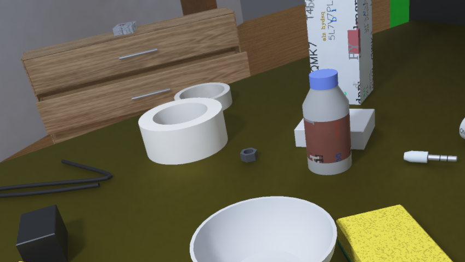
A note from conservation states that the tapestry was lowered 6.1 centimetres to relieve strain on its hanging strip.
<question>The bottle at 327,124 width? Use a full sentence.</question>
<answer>The span of the bottle at 327,124 from edge to edge is 4.9 centimetres.</answer>
